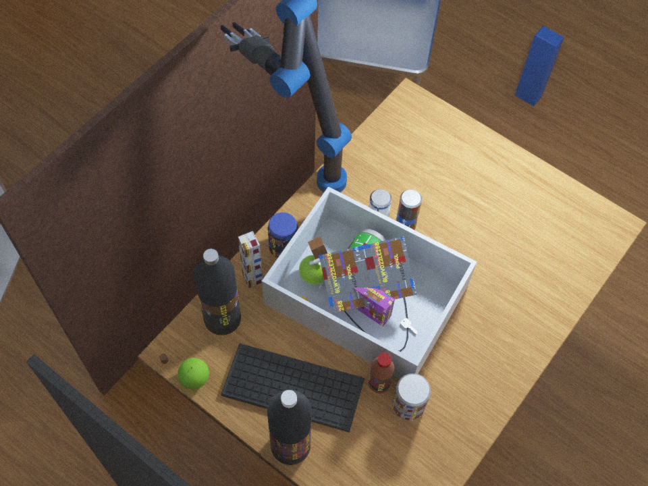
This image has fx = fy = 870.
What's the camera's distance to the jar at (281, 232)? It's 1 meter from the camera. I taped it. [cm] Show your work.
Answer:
Depth ~ 100.0 cm (your figure)
Answer: 100.0 cm
